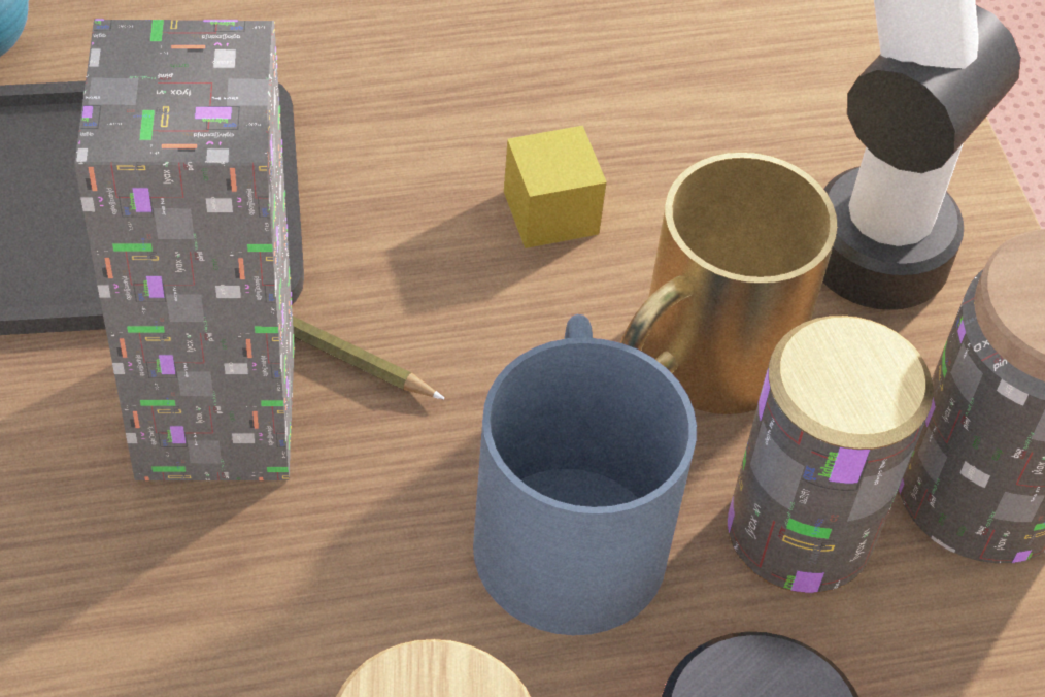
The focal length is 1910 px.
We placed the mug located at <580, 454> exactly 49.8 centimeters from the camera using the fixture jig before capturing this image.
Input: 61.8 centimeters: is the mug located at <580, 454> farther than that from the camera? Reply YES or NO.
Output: NO
